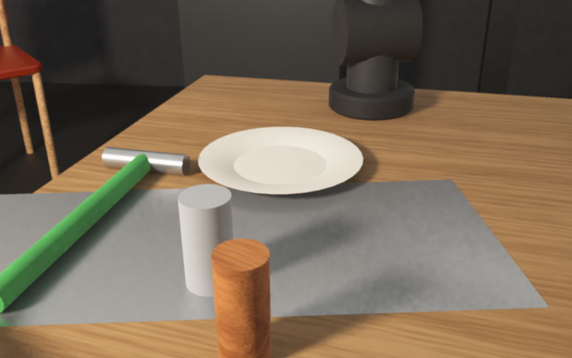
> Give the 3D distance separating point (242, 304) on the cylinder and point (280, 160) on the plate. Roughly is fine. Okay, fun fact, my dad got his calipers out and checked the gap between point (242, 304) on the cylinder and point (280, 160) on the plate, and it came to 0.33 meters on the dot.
The stated value is 0.33 meters.
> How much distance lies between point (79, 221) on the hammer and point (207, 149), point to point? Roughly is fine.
It comes to 0.2 meters.
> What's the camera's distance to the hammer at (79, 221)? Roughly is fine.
0.5 meters from the camera.
